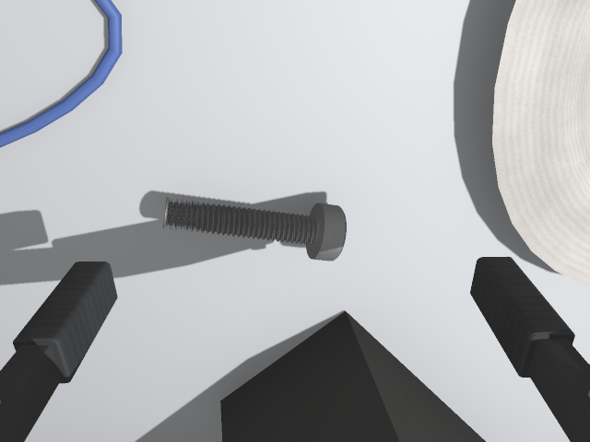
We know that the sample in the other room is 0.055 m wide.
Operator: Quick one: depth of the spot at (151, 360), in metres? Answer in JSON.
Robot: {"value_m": 0.215}
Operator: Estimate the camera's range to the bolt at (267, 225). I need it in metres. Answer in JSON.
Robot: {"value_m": 0.171}
